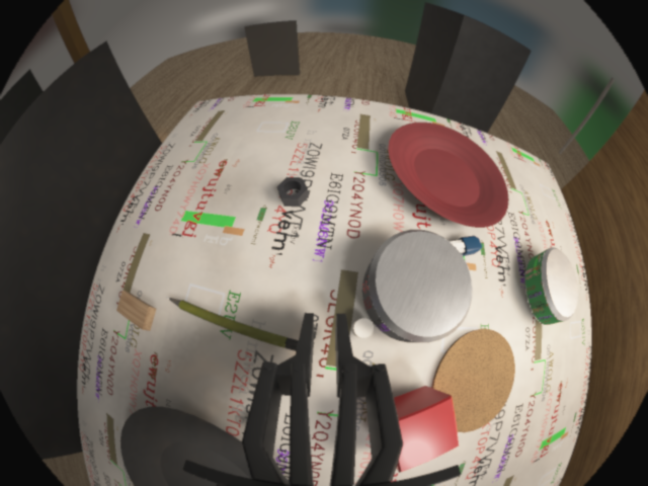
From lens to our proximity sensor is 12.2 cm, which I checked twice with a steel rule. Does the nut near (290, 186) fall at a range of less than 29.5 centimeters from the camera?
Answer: Yes
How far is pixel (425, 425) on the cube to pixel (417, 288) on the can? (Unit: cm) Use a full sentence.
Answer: As the crow flies, pixel (425, 425) on the cube to pixel (417, 288) on the can is 9.3 centimeters.
